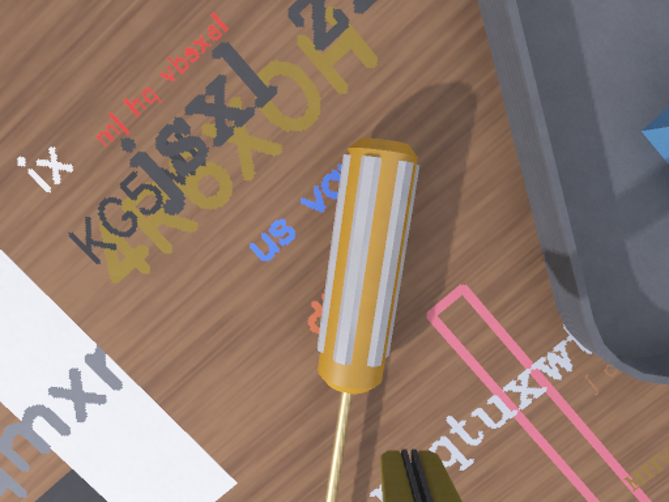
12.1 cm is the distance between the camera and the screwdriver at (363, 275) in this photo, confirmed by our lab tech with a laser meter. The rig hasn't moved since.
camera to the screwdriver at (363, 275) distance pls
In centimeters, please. 12.1
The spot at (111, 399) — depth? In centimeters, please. 14.8
